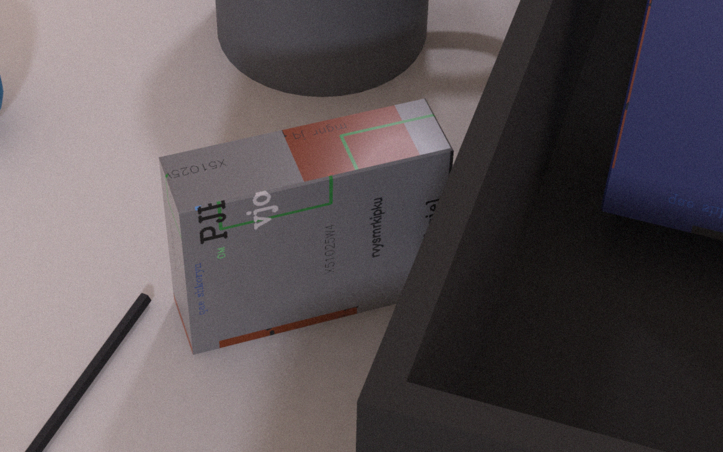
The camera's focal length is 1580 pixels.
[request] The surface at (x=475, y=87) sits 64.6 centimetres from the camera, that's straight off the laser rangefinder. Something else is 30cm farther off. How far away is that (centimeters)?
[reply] Going by the figure you gave, it's 94.6cm.
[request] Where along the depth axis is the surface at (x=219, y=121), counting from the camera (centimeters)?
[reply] That's 63cm.
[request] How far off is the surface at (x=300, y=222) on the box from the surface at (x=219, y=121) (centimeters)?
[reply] 12.4cm
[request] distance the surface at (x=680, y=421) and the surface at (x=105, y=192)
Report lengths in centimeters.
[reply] It comes to 23cm.
